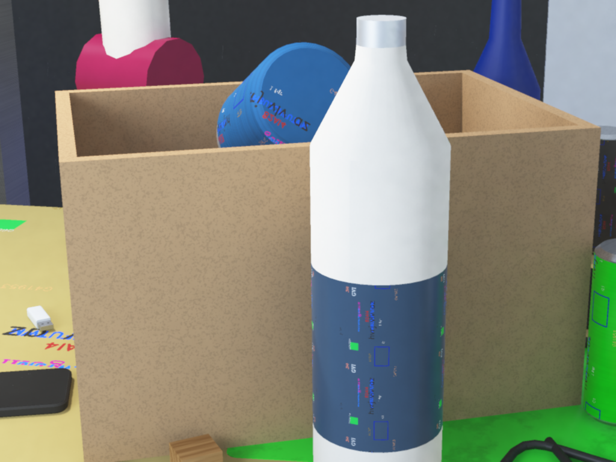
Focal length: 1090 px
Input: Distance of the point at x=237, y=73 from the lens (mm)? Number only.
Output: 3605
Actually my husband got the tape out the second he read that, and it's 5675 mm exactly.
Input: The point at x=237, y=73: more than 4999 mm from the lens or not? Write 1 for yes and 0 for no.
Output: 1
